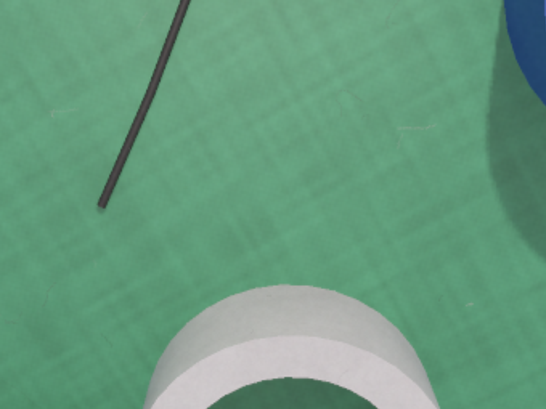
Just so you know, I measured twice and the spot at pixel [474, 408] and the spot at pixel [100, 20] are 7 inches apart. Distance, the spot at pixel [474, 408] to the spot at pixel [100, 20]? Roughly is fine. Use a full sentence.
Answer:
A straight line from the spot at pixel [474, 408] to the spot at pixel [100, 20] would be 7 inches long.
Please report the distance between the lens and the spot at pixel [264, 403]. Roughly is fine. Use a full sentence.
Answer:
The spot at pixel [264, 403] has a depth from the camera of 14 inches.
